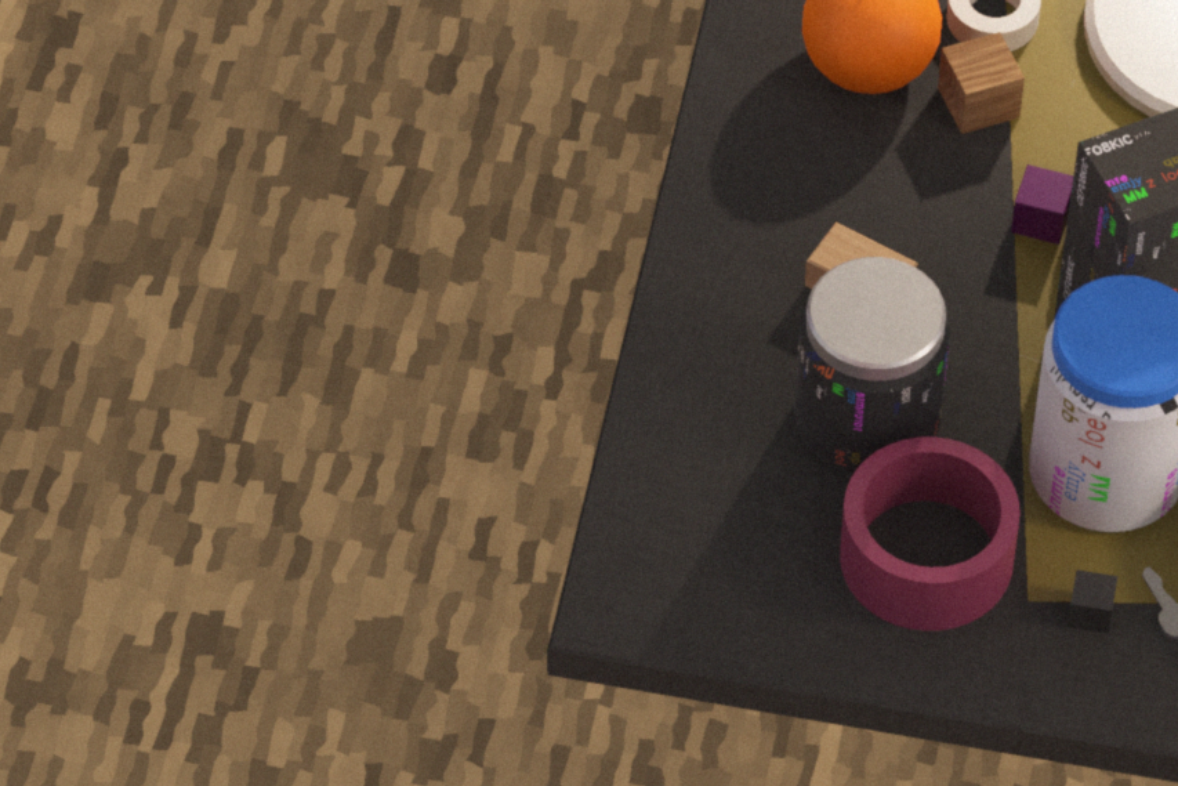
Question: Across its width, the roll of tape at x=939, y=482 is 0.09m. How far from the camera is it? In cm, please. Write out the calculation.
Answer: Physical size: about 9.0 cm (given)
Opposite edges: (843, 523), (1015, 544)
Size in the image = sqrt((1015 - 843)^2 + (544 - 523)^2) = 173 px
Focal length: about 4740 px
Depth = focal length * physical size / size in the image = 4740 * 9.0 / 173 = 246.6 cm
